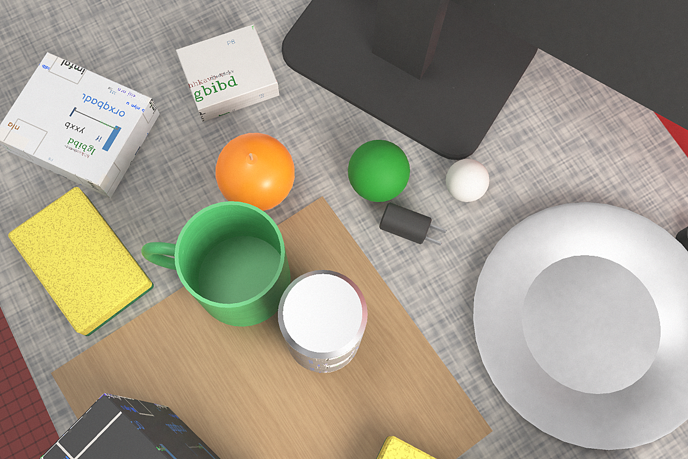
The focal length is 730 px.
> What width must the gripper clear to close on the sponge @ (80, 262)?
7.4 centimeters.
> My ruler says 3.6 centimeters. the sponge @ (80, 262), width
3.6 centimeters.
